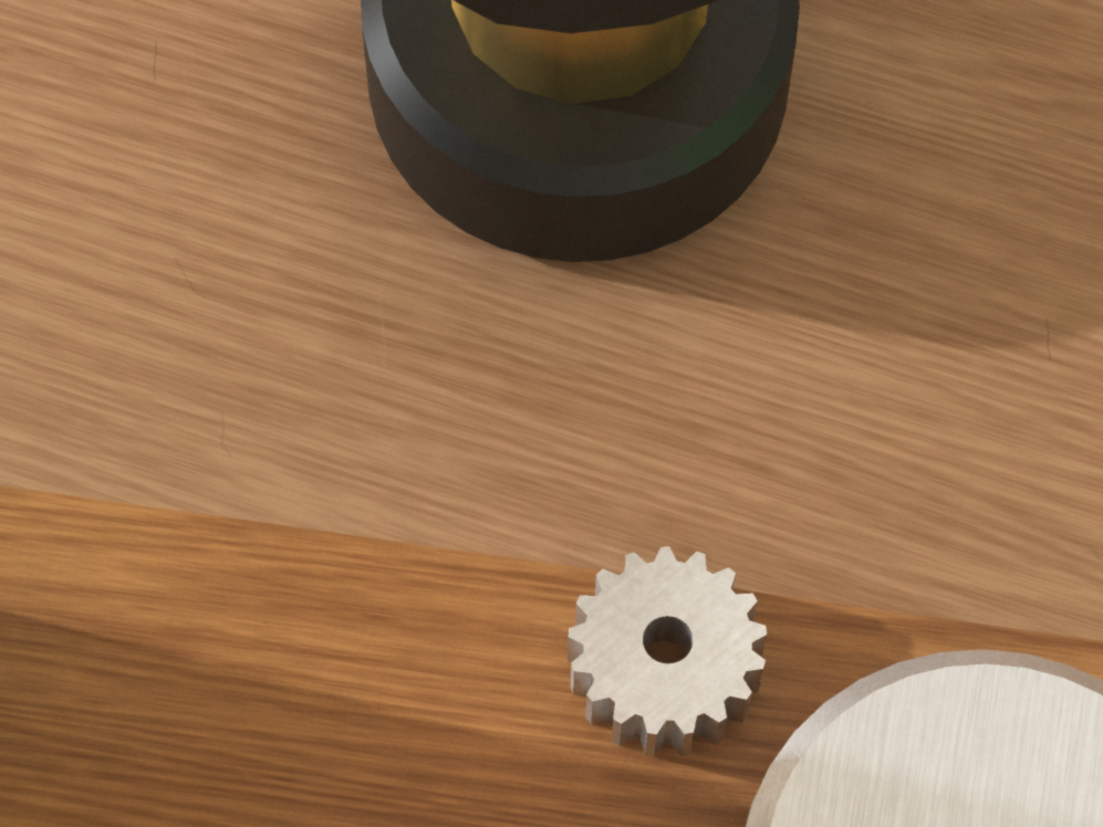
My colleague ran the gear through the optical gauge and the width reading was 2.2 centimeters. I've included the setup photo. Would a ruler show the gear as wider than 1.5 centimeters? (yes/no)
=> Yes
